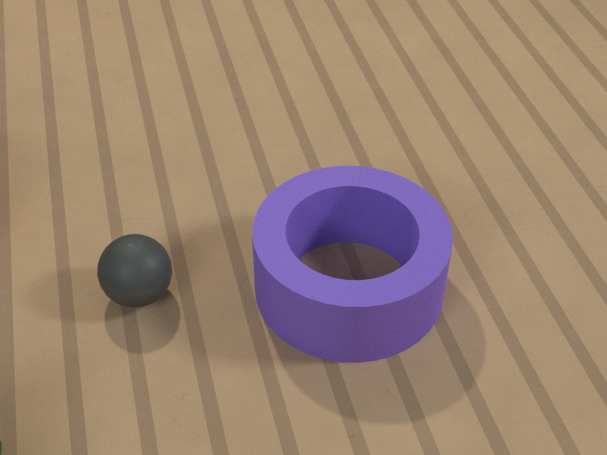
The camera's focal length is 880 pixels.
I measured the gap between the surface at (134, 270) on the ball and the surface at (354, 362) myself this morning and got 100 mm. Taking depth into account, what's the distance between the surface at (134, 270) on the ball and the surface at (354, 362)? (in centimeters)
I get 10 cm.
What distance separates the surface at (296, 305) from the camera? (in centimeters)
That's 35.7 cm.
